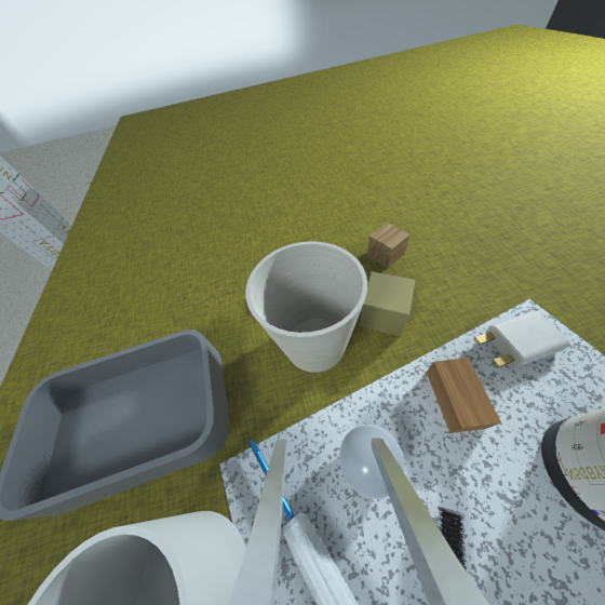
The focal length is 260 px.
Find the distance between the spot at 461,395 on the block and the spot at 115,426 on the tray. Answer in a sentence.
A string stretched from the spot at 461,395 on the block to the spot at 115,426 on the tray would measure 11.3 in.
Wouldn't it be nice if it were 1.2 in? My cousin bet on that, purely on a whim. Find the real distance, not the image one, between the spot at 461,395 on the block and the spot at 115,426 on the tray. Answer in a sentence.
The vector from the spot at 461,395 on the block to the spot at 115,426 on the tray has a length of 11.3 in.
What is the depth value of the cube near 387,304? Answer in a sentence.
The distance between the lens and the cube near 387,304 is 8.7 in.
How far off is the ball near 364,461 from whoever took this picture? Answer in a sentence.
The ball near 364,461 is at a depth of 6.1 in.
